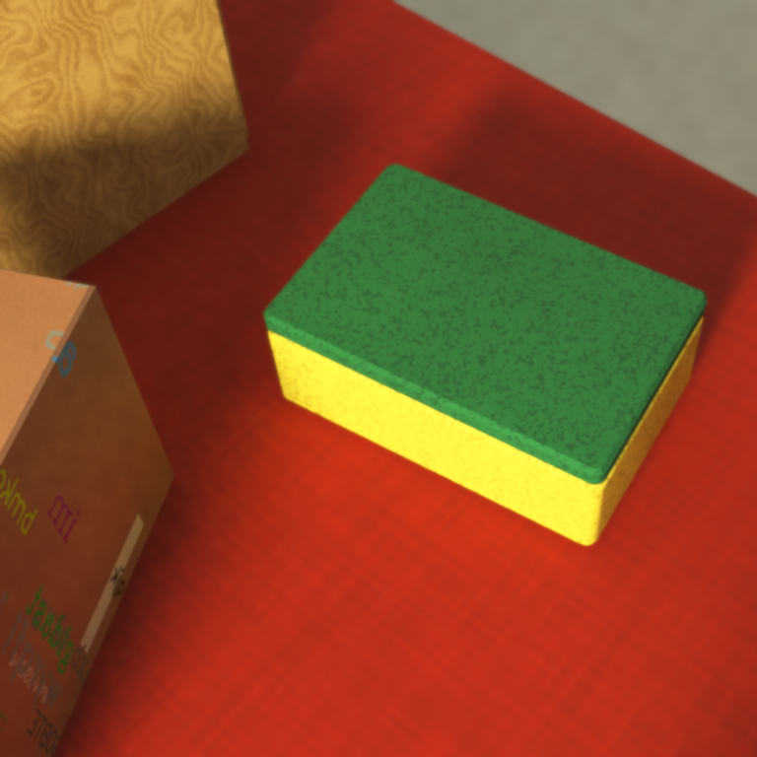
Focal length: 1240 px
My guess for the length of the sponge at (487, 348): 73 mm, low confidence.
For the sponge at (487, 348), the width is 64 mm.
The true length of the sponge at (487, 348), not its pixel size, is 92 mm.
